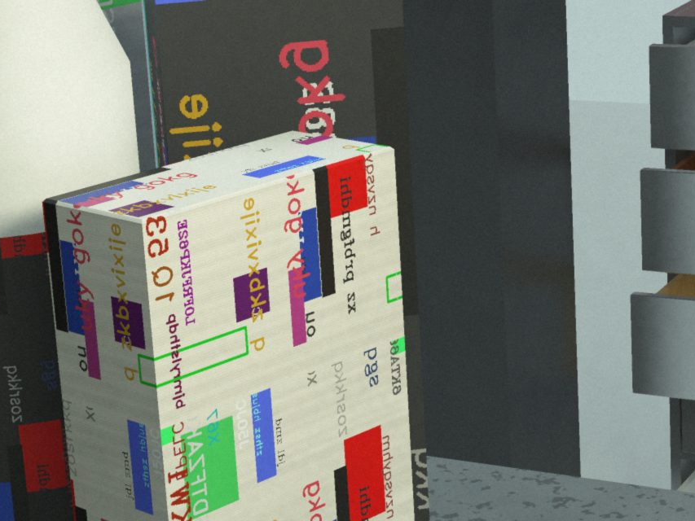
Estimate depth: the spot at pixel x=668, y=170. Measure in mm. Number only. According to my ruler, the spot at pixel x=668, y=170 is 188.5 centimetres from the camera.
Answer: 1885
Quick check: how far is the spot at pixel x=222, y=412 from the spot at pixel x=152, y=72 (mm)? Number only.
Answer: 121
